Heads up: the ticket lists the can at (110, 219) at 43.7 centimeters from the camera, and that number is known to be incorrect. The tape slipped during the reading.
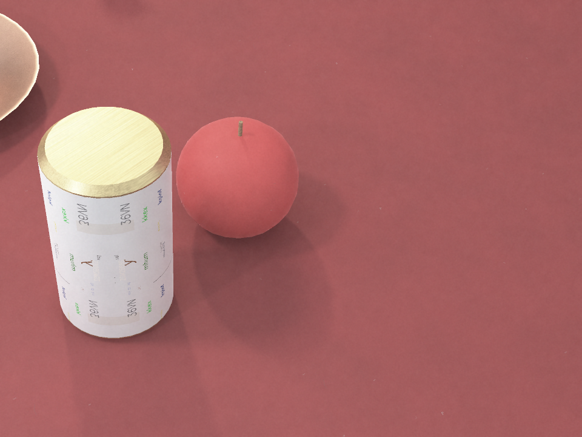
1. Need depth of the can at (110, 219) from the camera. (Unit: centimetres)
Approx. 45.3 centimeters.
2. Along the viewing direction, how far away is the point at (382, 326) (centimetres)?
Approx. 55 centimeters.
